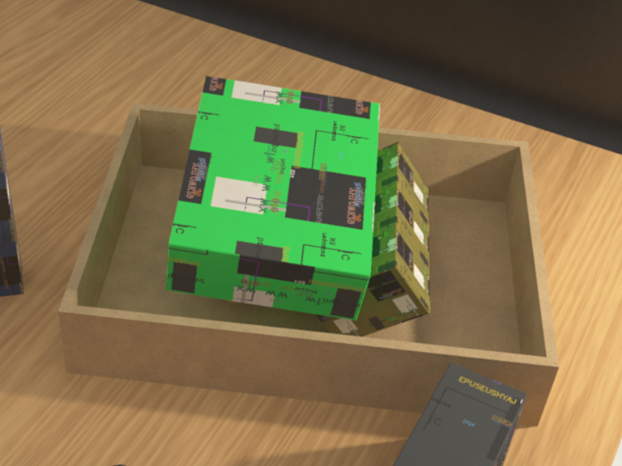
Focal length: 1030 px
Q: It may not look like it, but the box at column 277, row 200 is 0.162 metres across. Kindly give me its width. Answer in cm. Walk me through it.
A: Actual size ≈ 16.2 cm (your figure)
So the width is 16.2 cm.
